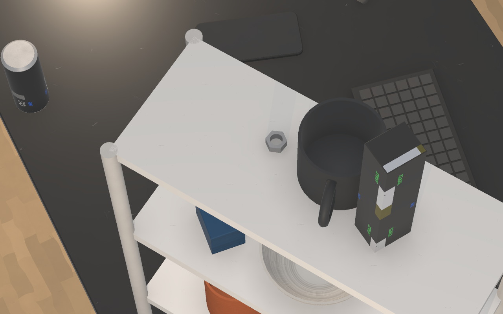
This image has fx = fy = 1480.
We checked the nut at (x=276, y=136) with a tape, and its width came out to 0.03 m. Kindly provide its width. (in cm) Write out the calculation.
Real size = 3.0 cm (given)
No estimate is needed, so the answer is 3.0 cm.
